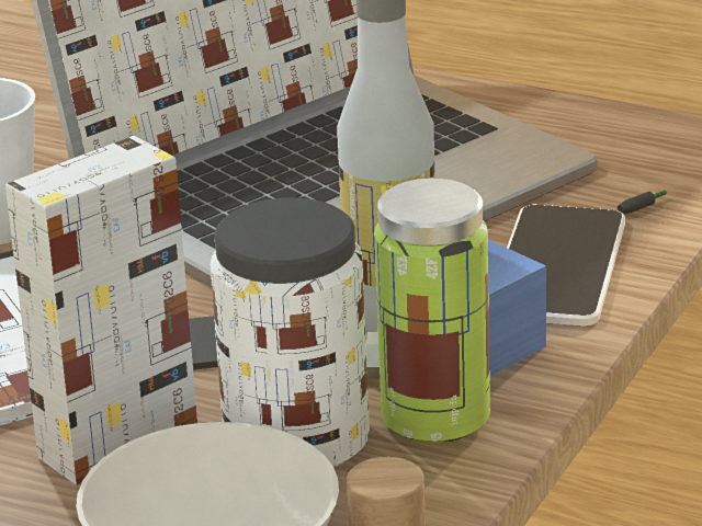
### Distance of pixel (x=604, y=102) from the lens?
1.86 m.

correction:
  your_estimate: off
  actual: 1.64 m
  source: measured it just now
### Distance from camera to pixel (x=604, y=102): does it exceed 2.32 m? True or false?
False.

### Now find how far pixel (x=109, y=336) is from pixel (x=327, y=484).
0.14 m.

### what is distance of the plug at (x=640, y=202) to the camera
1.5 m.

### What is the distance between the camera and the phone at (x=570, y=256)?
1.44 m.

